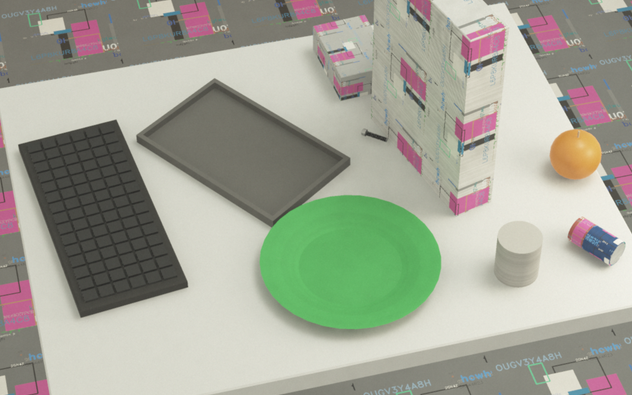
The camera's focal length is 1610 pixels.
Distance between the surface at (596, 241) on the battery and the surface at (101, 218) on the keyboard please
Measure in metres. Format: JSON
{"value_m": 0.59}
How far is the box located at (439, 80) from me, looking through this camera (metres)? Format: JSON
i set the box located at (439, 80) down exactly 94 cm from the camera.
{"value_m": 0.94}
